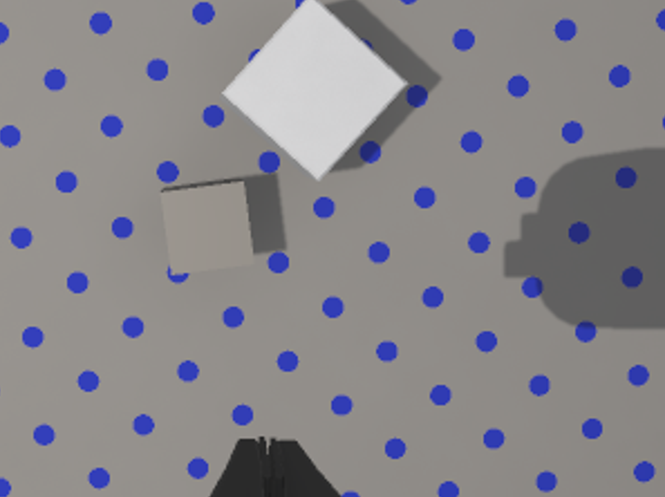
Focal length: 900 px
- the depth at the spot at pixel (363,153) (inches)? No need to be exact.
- 15 in
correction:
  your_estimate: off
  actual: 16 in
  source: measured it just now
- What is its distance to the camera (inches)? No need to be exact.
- 16 in
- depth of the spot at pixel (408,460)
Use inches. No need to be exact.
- 17 in
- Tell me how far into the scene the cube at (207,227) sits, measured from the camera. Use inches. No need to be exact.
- 14 in
